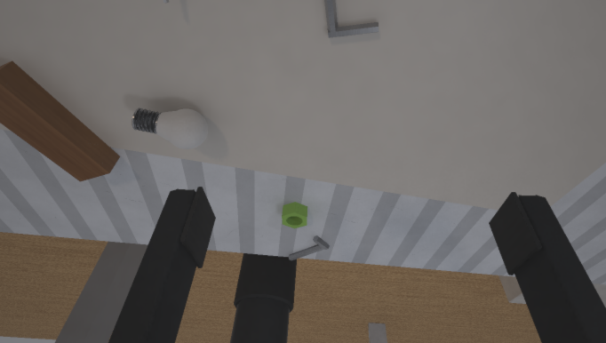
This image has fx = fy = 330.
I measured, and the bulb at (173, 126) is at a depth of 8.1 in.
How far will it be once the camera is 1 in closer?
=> 7.1 in.
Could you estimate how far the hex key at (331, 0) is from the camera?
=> 6.3 in.
